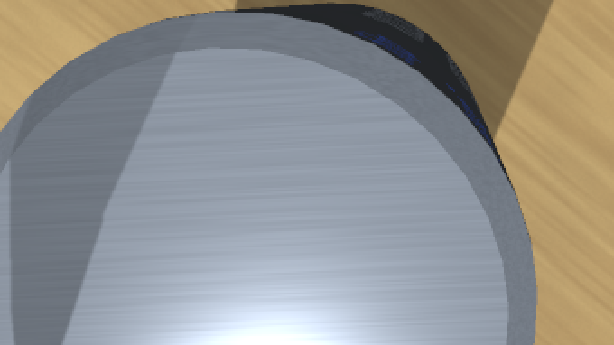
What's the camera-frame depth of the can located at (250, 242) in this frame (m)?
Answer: around 0.092 metres
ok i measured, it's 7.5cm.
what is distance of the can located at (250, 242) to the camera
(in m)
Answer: 0.075 metres
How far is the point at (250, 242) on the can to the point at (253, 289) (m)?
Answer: around 0.005 metres
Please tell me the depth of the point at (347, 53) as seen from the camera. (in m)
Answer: around 0.071 metres
